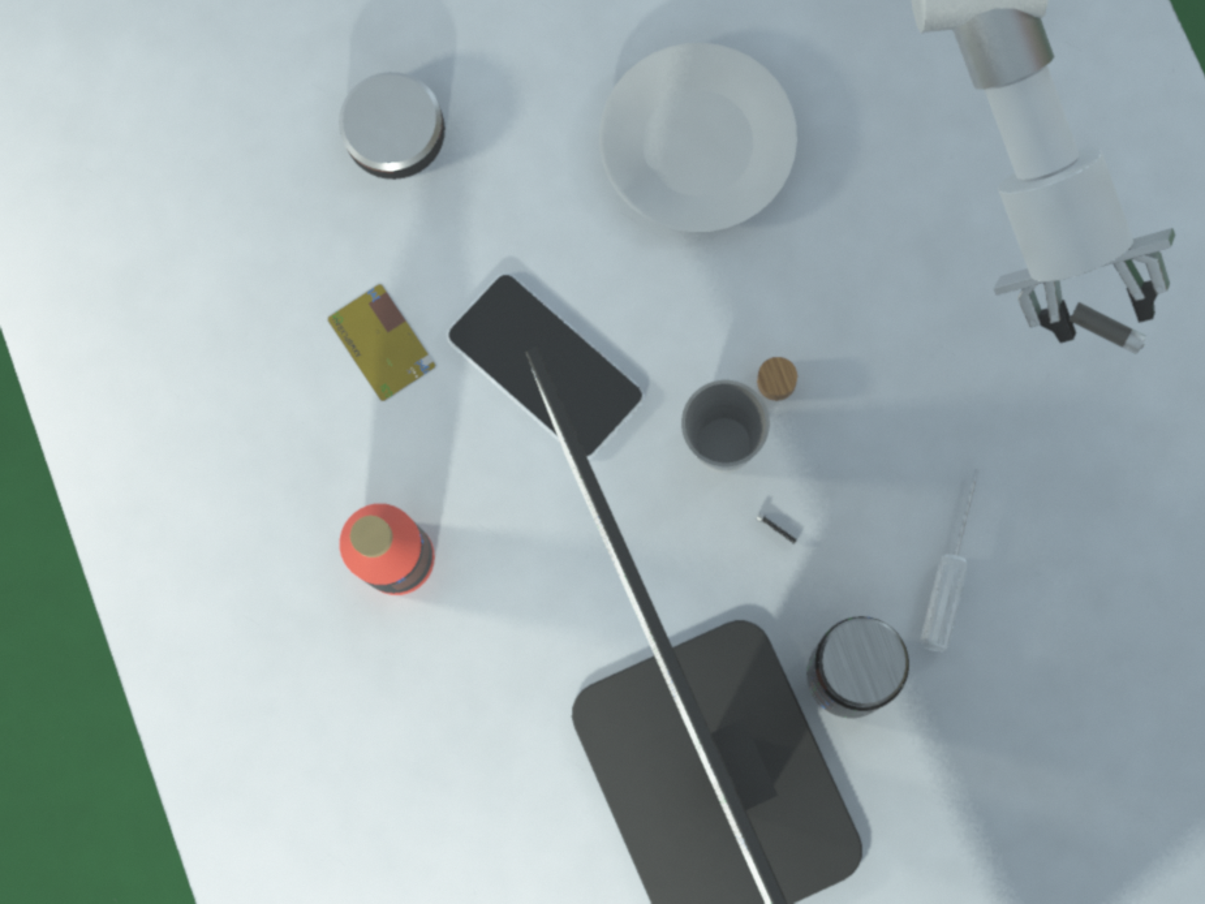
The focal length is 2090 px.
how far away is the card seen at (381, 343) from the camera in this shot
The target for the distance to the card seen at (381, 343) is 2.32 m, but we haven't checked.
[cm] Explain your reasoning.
Physical size ≈ 5.3 cm
Endpoints: (353, 360), (408, 324)
Apparent size = √((408 − 353)² + (360 − 324)²) = 66 px
Depth = focal length × physical size / apparent size = 2090 × 5.3 / 66 = 167.8 cm
